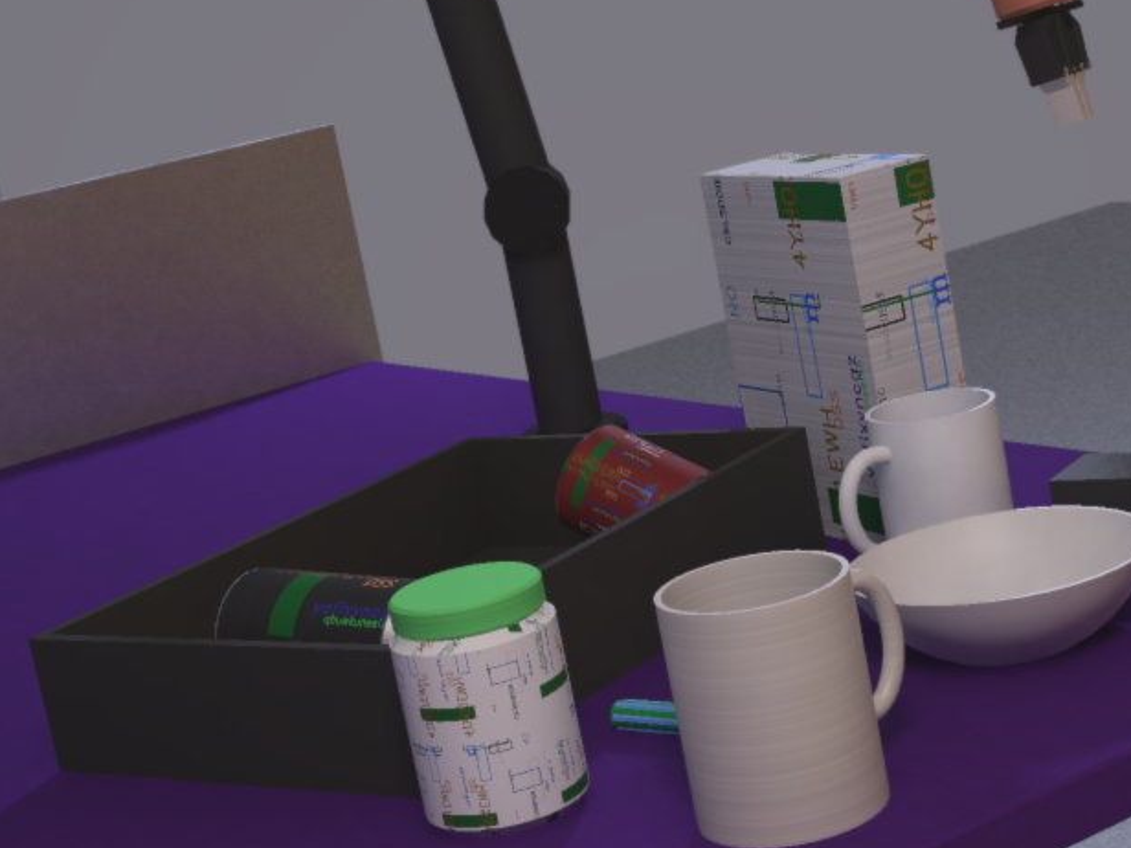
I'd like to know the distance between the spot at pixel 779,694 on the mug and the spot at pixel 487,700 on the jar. 14.4cm
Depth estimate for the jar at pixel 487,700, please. 110.6cm
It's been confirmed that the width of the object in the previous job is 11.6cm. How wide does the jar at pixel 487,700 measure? 7.5cm
